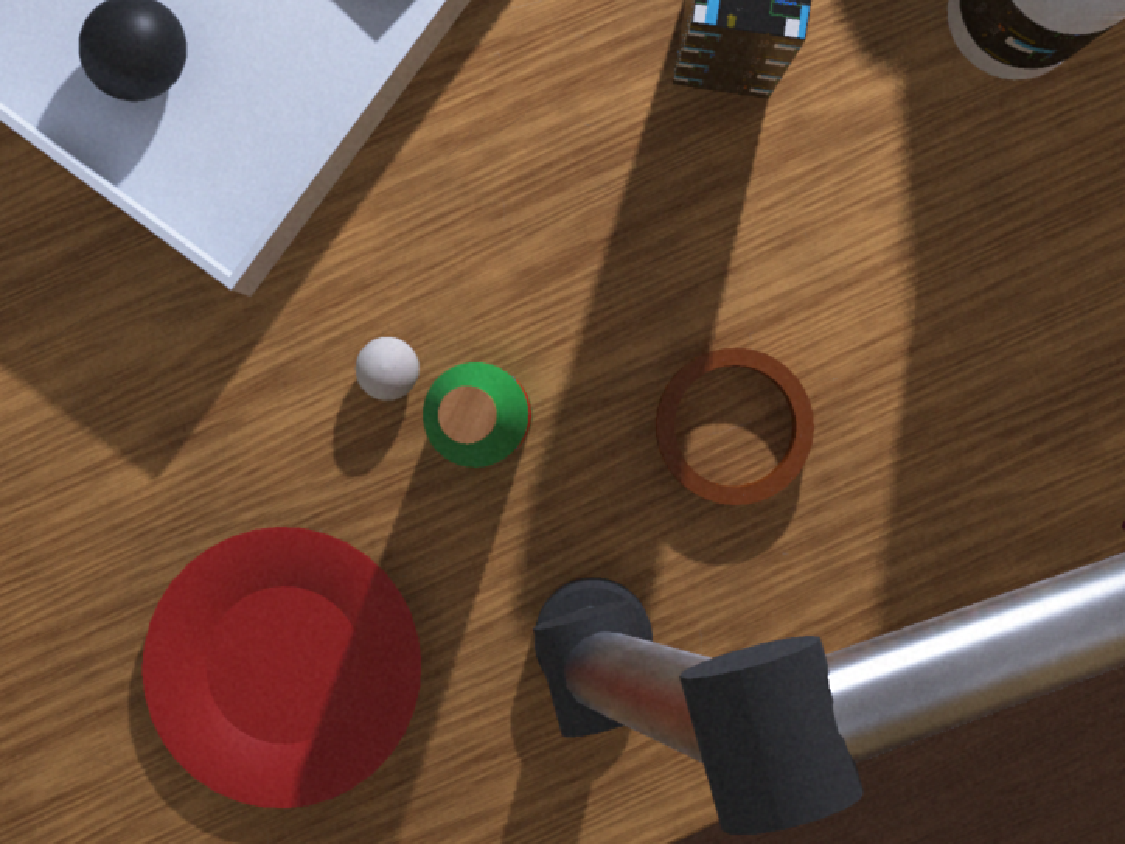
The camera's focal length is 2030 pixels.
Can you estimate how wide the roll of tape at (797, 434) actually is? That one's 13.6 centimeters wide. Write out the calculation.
Real span ≈ 13.6 cm, as given
No estimate is needed, so the answer is 13.6 cm.
